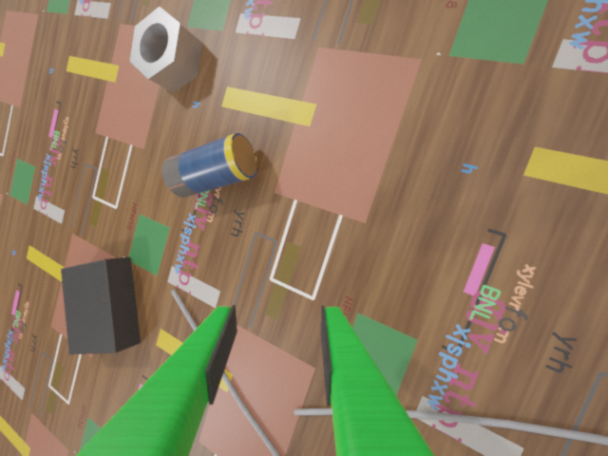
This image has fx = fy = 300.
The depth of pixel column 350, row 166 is 15.9cm.
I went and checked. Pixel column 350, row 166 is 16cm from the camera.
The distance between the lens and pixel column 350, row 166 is 16cm.
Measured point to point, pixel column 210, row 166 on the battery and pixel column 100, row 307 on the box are 13.1cm apart.
